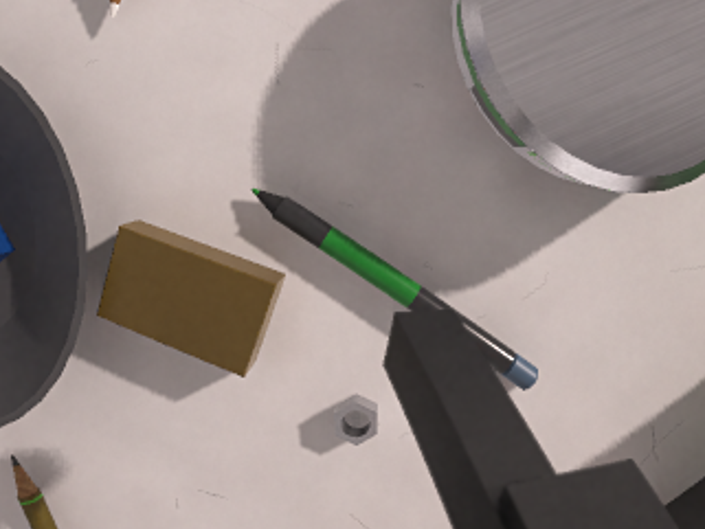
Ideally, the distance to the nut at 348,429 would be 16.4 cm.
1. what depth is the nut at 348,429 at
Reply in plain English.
The distance between the lens and the nut at 348,429 is 19.1 cm.
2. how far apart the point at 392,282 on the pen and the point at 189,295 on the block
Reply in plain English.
Between the point at 392,282 on the pen and the point at 189,295 on the block, the distance is 5.8 cm.
